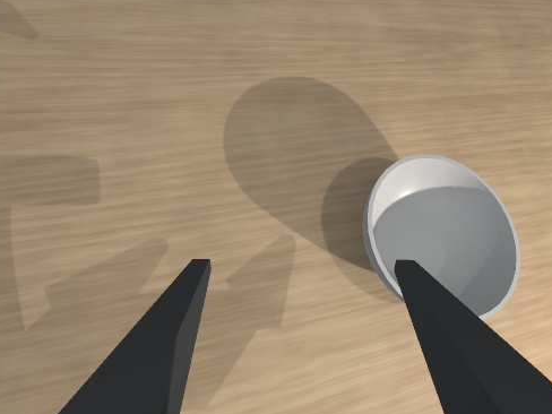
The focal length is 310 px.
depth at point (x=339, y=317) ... 8.1 in
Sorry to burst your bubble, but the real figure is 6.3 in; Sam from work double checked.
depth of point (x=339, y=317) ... 6.3 in
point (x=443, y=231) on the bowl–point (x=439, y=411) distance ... 3.7 in
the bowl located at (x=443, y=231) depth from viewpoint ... 7.2 in
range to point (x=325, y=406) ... 5.7 in
